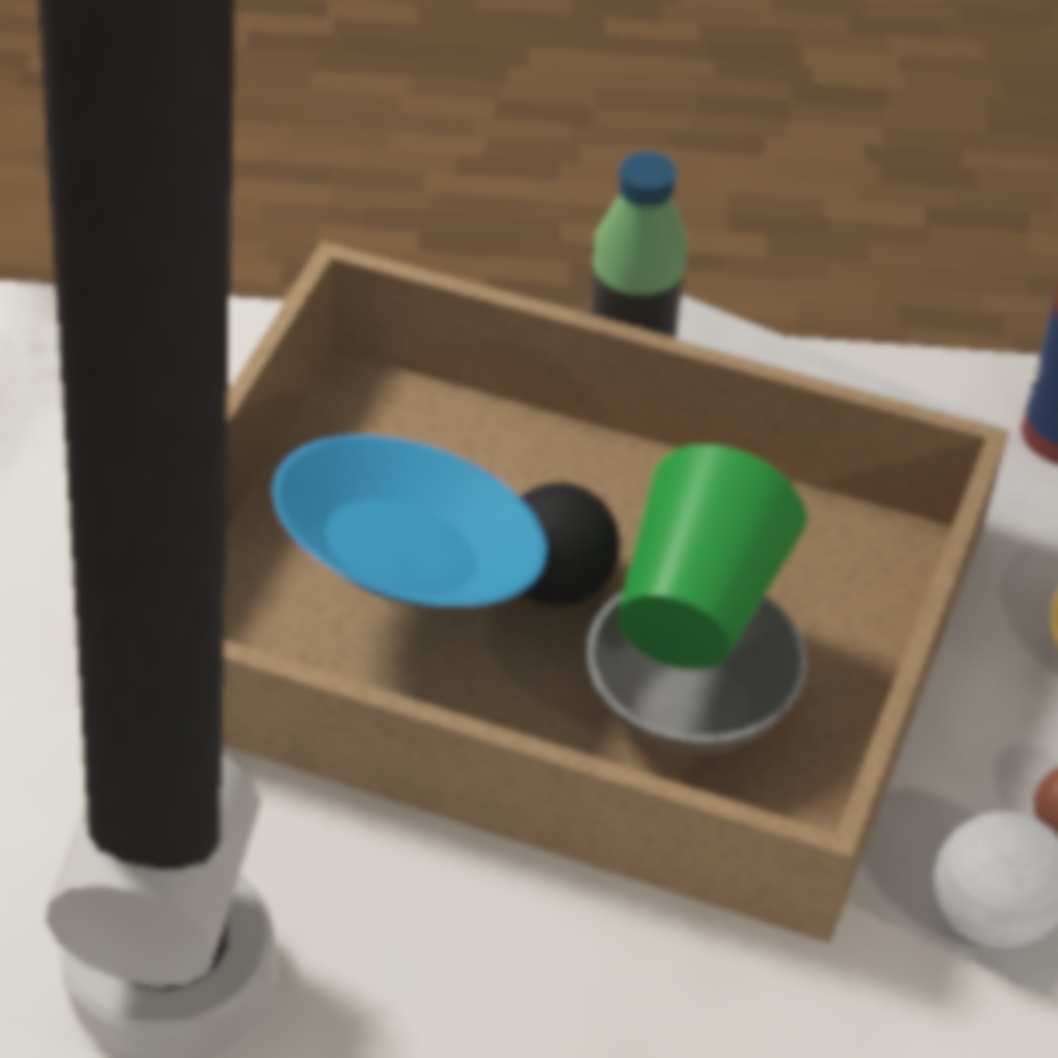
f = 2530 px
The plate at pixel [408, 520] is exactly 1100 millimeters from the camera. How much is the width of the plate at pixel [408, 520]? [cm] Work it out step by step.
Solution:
Depth ≈ 110.0 cm (given)
Edge pixels: (275, 478), (539, 566)
Span in pixels = √((539 - 275)² + (566 - 478)²) = 278 px
Physical span = depth × span in pixels / focal length = 110.0 × 278 / 2530 = 12.1 cm
